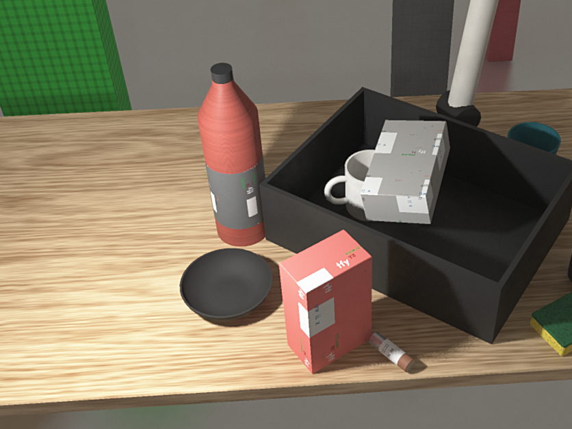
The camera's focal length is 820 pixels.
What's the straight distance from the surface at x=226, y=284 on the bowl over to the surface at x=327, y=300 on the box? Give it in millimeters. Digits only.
254
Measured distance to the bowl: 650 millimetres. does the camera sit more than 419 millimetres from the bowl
yes
